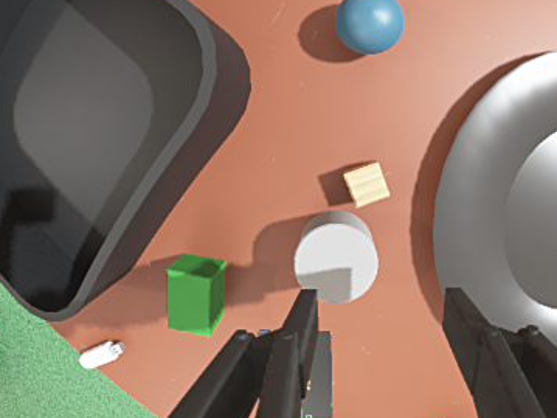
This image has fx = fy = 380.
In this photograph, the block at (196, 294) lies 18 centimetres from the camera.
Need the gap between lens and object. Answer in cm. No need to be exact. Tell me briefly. 18 centimetres, going by the figure you gave.
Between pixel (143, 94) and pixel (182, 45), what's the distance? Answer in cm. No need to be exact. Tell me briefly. It comes to 3 centimetres.
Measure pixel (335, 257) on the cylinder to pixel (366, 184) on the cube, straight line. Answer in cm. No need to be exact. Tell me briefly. Straight line: 4 centimetres.
